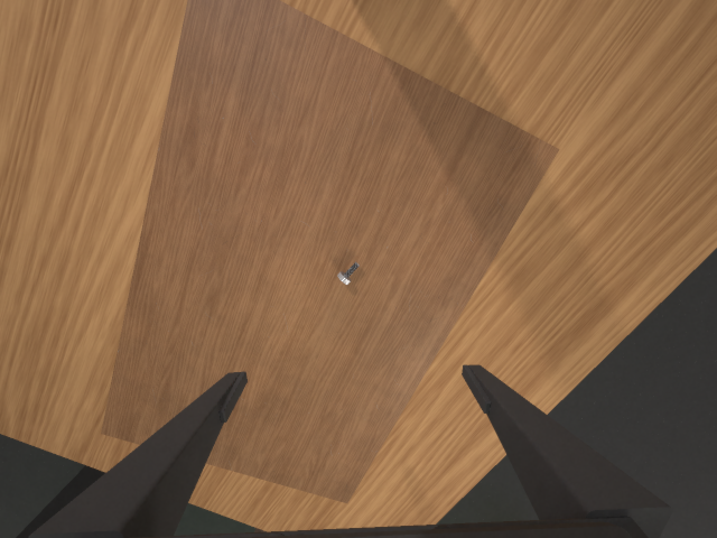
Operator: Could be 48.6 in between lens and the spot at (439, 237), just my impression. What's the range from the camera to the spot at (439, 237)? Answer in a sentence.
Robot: The z-distance from the camera to the spot at (439, 237) is 10.2 in.
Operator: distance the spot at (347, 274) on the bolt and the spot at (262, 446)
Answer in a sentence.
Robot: The segment joining the spot at (347, 274) on the bolt and the spot at (262, 446) has a length of 10.1 in.
